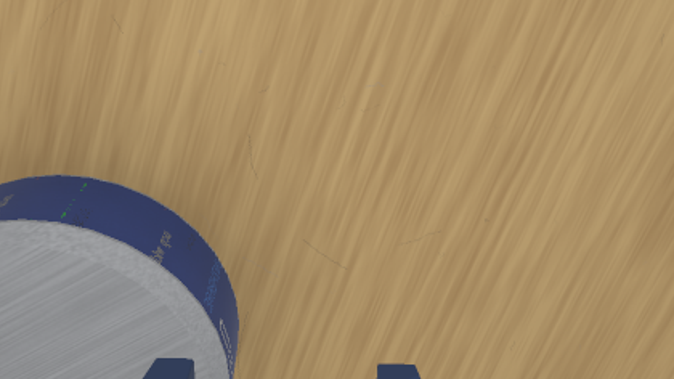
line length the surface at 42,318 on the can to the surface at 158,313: 0.025 m.
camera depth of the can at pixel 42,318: 0.16 m.
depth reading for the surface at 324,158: 0.186 m.
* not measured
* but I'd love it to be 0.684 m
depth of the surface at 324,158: 0.186 m.
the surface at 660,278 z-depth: 0.204 m.
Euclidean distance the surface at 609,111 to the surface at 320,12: 0.076 m.
